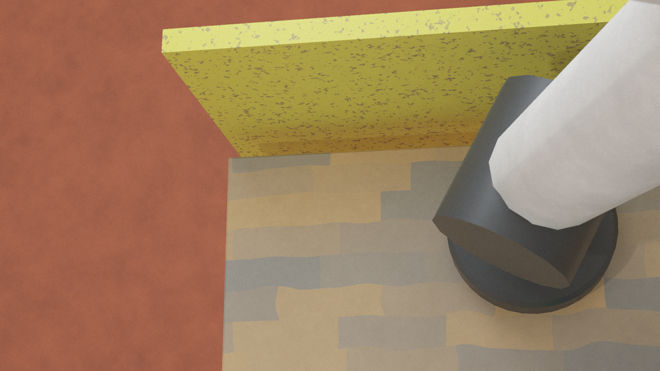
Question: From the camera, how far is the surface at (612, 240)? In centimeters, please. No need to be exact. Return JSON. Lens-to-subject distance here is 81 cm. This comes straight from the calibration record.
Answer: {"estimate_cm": 81}

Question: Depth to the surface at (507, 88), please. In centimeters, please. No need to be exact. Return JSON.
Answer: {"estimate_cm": 72}

